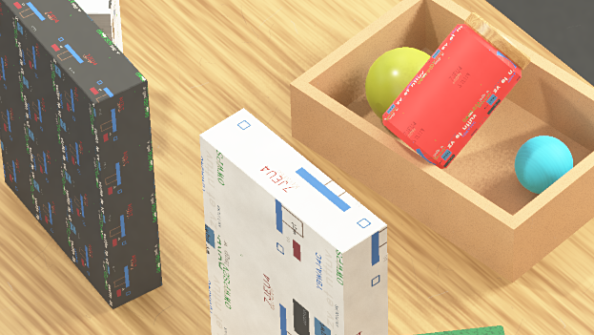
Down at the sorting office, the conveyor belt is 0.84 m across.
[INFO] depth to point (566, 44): 4.84 m
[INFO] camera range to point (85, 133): 3.48 m
